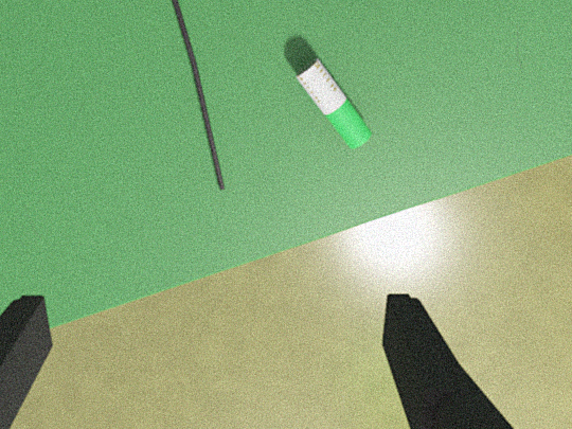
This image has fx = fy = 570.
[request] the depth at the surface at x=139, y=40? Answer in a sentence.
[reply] Measured from the camera, the surface at x=139, y=40 is 11 in away.
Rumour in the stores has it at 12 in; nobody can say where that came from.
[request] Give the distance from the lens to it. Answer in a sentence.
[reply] The range from the camera to the surface at x=139, y=40 is 11 in.
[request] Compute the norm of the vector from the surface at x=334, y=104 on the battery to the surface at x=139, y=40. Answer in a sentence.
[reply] From the surface at x=334, y=104 on the battery to the surface at x=139, y=40 it is 4 in.
